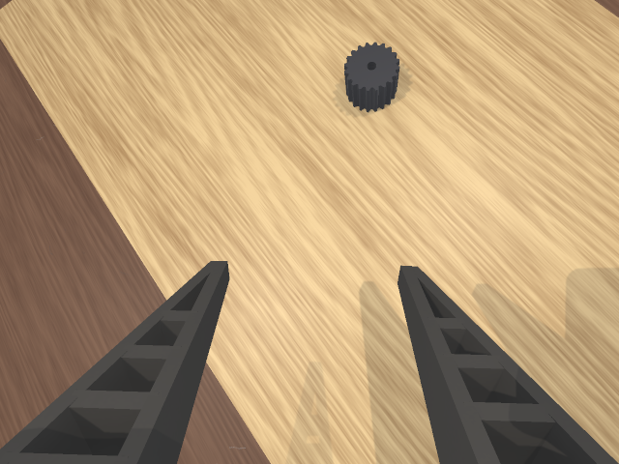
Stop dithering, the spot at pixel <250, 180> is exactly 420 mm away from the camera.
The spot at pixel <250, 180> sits 420 mm from the camera.
